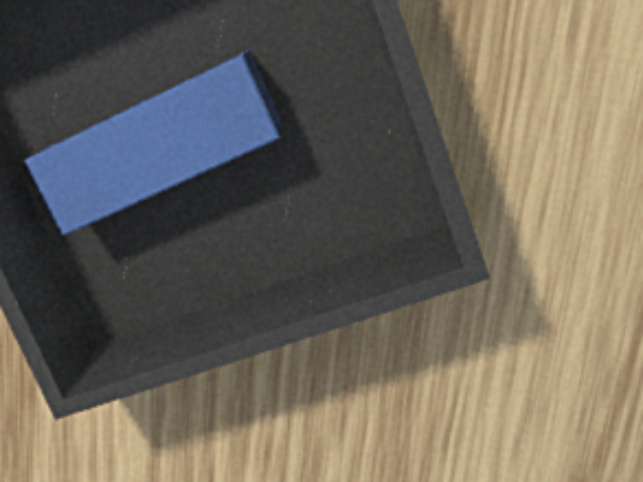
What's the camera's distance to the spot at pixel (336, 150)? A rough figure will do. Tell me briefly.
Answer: Depth: 14 inches.
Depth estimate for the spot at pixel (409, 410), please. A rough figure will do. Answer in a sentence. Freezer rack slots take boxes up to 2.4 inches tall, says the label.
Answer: It's 15 inches away.
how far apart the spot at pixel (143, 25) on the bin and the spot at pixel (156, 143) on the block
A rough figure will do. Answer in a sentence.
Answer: The distance is about 2 inches.
